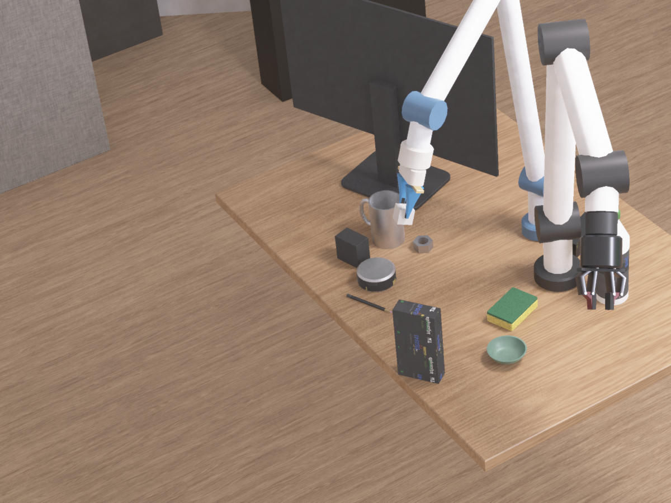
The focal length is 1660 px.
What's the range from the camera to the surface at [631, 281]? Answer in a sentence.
The camera is separated from the surface at [631, 281] by 3.55 m.

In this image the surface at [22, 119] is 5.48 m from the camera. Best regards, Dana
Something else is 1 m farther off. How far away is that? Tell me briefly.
Going by the figure you gave, it's 6.48 m.

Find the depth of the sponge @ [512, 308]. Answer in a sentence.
Relative to the camera, the sponge @ [512, 308] sits at a depth of 3.47 m.

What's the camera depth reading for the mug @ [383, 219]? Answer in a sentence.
The distance from the camera to the mug @ [383, 219] is 3.66 m.

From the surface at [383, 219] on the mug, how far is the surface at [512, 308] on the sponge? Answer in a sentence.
A string stretched from the surface at [383, 219] on the mug to the surface at [512, 308] on the sponge would measure 0.38 m.

